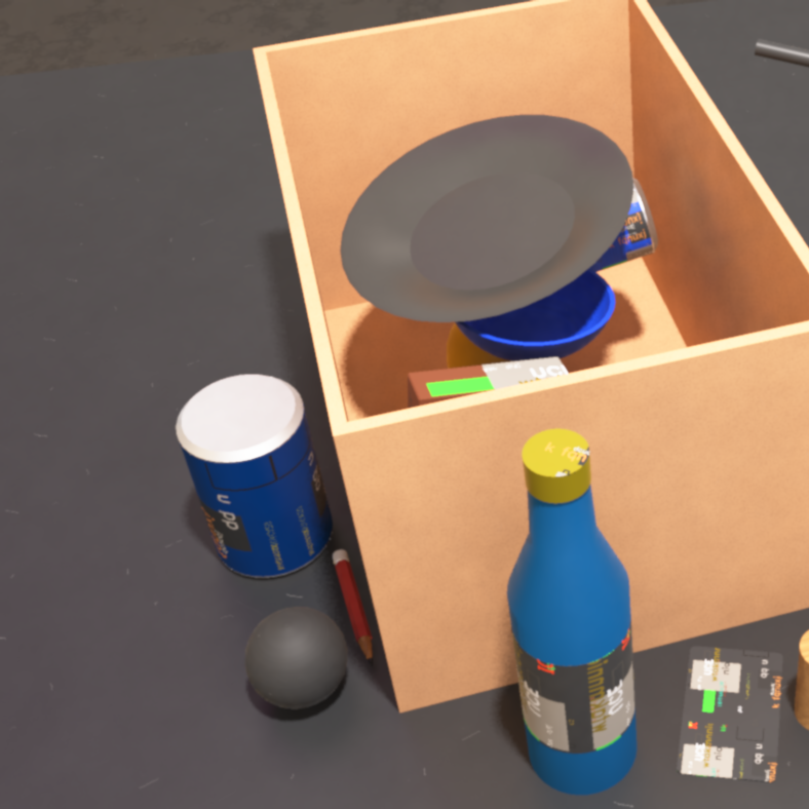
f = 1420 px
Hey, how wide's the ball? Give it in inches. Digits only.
2.2

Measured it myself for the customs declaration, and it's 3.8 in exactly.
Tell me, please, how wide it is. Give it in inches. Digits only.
3.8

